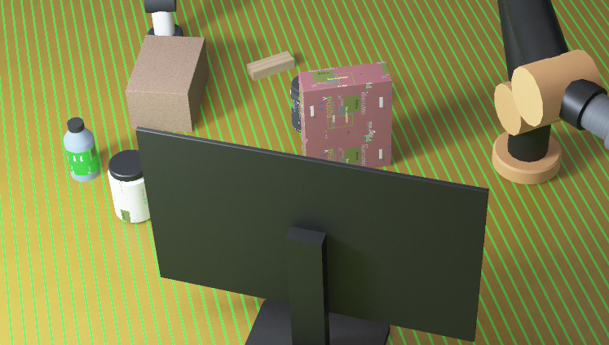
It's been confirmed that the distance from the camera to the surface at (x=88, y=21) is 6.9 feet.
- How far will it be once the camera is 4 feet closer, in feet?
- Going by the figure you gave, it's 2.9 feet.
